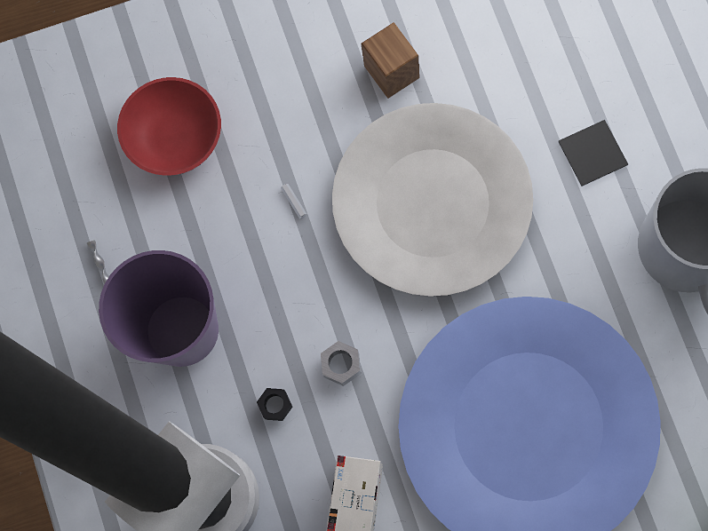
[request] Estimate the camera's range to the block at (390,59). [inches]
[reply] 44.3 inches
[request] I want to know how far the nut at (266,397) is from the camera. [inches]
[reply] 43.4 inches
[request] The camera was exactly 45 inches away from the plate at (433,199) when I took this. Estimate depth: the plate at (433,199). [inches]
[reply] 45 inches
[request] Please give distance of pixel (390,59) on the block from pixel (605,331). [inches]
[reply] 11.9 inches
